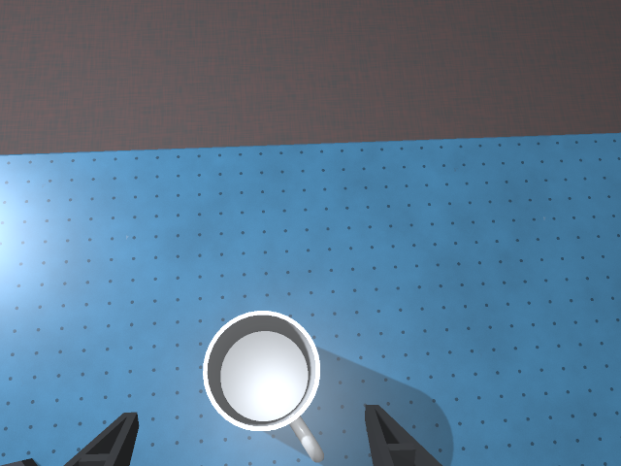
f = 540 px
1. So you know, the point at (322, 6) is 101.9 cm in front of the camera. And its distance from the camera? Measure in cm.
101.9 cm
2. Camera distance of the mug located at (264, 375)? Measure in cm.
35.3 cm
